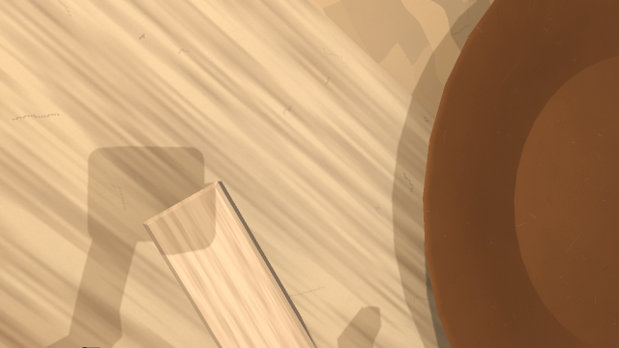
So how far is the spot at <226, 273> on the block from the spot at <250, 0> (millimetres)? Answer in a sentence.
They're about 110 millimeters apart.
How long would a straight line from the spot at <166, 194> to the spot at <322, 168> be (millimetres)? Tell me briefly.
About 64 millimeters apart.
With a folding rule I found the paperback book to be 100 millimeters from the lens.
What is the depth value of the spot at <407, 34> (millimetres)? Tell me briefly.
Estimated at 176 millimeters.
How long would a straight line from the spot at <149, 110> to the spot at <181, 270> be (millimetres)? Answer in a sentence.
The distance is about 69 millimeters.
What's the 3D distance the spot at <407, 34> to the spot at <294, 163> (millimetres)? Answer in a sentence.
It comes to 78 millimeters.
